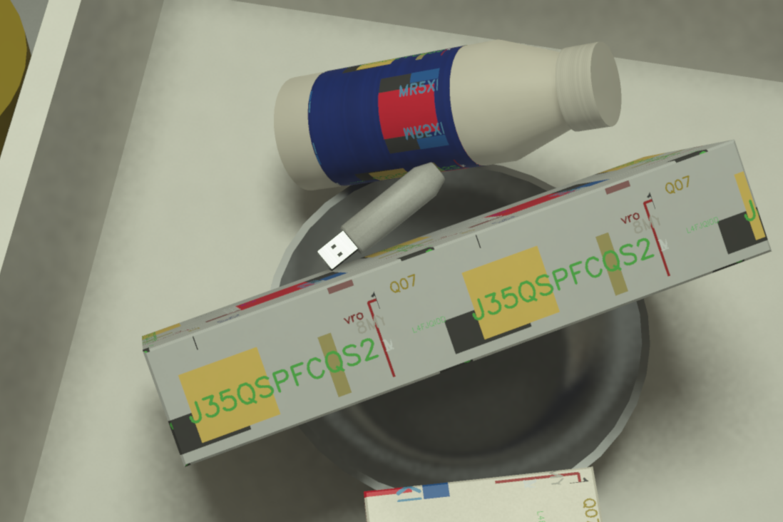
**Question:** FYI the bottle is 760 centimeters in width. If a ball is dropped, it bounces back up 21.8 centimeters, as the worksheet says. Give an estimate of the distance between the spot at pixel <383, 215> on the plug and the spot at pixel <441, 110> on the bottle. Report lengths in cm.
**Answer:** approximately 4.4 centimeters

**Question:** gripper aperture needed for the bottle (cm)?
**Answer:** It looks closer to 4.4 centimeters, so I'd double-check that 760 centimeters.

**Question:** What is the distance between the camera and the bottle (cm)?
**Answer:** approximately 57.9 centimeters

